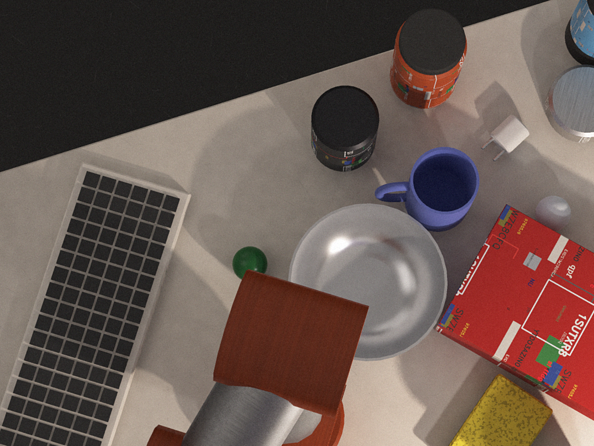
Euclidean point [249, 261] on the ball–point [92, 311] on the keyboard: 0.19 m
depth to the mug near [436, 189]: 1.85 m
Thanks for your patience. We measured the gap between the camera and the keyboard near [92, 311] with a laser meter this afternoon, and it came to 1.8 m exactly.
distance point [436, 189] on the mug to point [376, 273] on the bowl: 0.12 m
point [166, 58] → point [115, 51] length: 0.08 m
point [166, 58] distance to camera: 2.52 m
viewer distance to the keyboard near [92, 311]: 1.8 m
